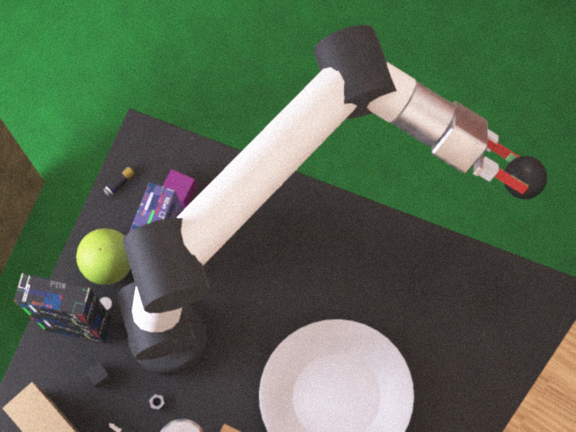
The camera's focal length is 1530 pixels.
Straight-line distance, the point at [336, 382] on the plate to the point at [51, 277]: 1.4 feet.
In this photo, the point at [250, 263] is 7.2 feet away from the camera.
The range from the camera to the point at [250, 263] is 7.2 feet.
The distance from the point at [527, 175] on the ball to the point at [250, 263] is 1.5 feet.
